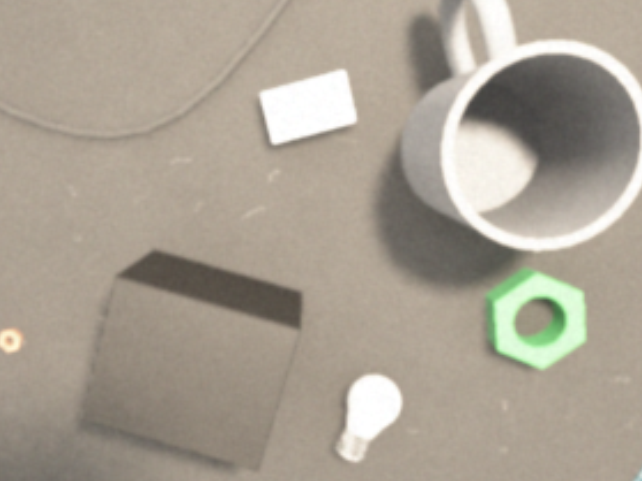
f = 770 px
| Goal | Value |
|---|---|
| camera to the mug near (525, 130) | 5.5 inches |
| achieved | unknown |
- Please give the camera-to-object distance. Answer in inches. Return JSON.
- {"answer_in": 14.5}
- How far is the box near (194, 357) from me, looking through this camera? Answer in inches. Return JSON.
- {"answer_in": 11.8}
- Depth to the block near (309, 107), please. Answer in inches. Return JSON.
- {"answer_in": 13.8}
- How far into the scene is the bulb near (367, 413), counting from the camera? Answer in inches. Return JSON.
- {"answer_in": 14.3}
